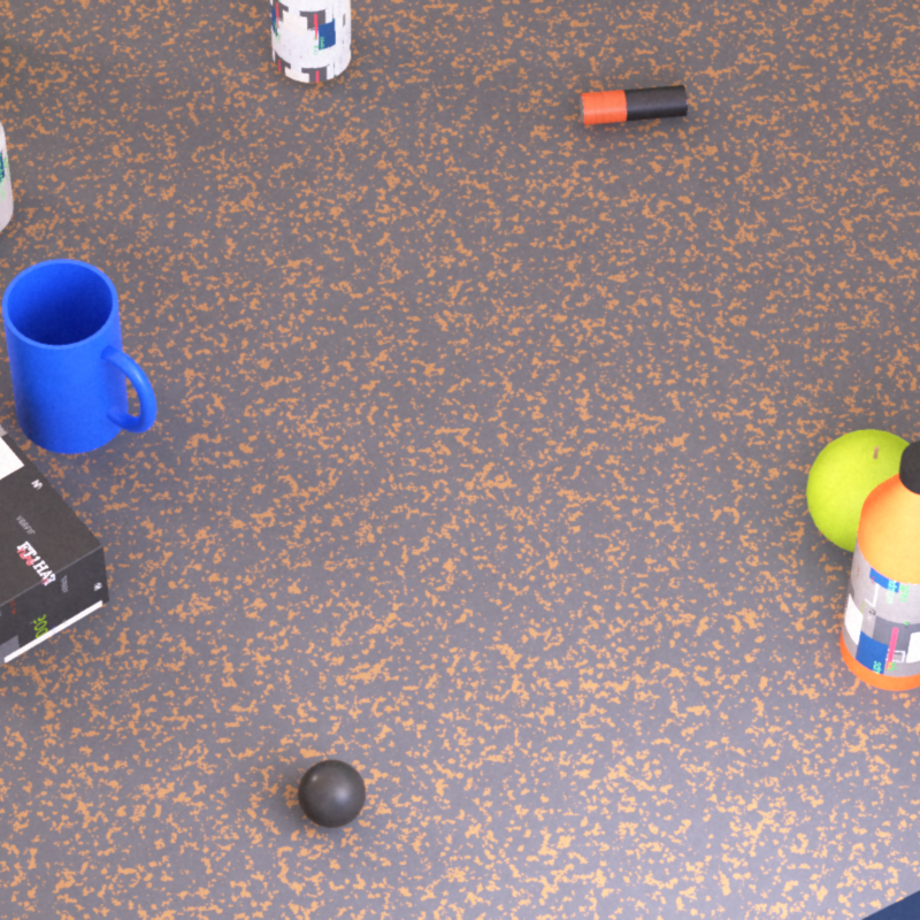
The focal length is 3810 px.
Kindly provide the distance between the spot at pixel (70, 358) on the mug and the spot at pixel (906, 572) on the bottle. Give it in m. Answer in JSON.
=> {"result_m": 0.52}
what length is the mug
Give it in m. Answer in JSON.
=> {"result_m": 0.12}
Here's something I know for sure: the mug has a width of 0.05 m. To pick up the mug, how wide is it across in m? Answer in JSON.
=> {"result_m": 0.05}
